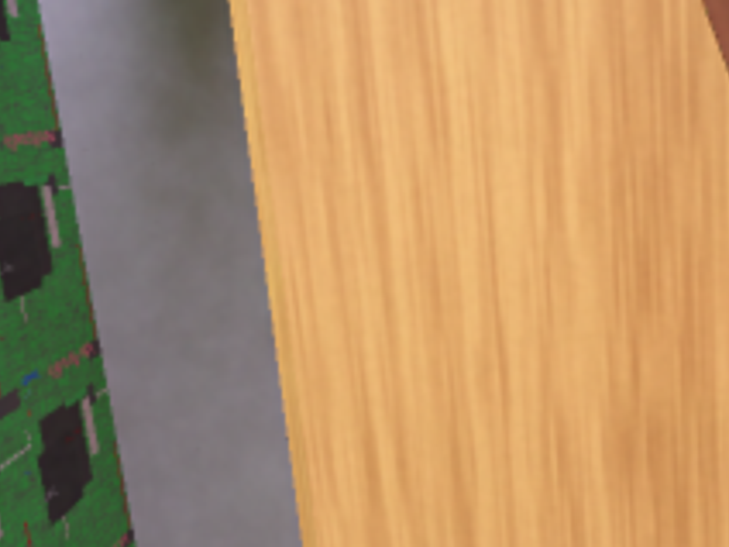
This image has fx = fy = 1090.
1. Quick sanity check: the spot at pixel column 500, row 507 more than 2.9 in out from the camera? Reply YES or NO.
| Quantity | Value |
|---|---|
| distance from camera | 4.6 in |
YES
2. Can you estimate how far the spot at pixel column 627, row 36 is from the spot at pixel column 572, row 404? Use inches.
1.5 in
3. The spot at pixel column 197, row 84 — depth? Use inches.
35.9 in
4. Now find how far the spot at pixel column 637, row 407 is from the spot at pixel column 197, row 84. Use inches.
32.7 in
